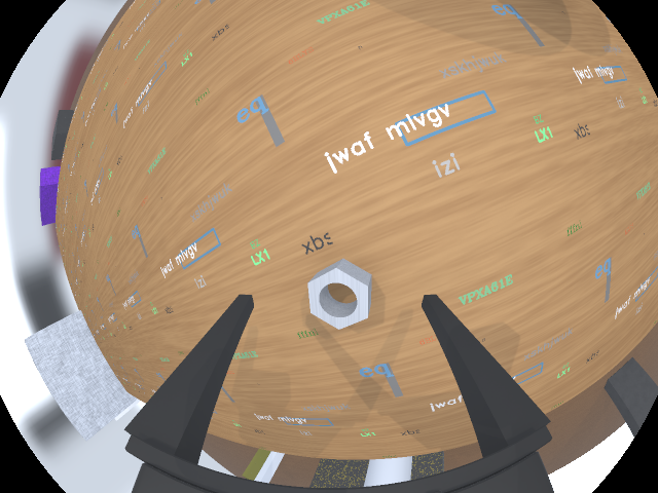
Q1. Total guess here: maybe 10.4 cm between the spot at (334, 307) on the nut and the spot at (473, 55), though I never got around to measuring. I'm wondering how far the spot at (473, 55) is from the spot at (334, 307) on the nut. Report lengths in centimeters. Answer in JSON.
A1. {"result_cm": 17.3}

